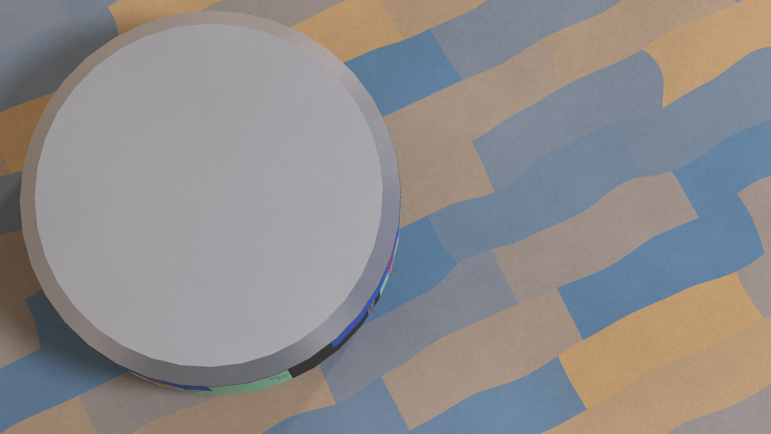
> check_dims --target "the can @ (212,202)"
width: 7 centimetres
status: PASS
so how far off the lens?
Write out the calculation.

Real size: about 7.0 cm (as stated)
Edge pixels: (21, 191), (399, 213)
Apparent size = sqrt((399 - 21)^2 + (213 - 191)^2) = 379 px
Focal length: about 2000 px
Depth = focal length * real size / apparent size = 2000 * 7.0 / 379 = 36.9 cm
